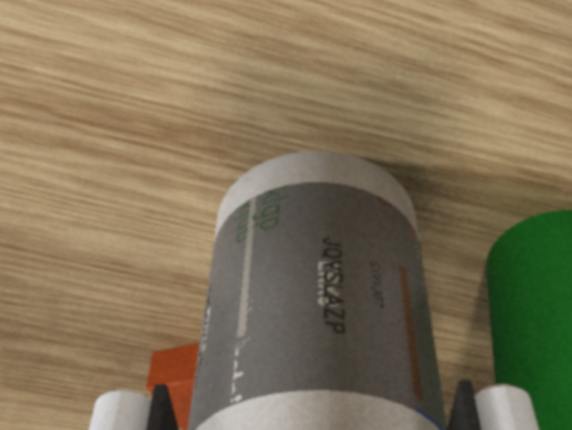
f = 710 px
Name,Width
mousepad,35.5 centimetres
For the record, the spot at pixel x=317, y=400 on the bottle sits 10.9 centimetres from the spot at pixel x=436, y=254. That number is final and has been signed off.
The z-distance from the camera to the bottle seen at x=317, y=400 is 15.2 centimetres.
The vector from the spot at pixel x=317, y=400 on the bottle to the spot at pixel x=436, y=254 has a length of 10.9 centimetres.
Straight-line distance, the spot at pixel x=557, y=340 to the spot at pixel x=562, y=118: 6.6 centimetres.
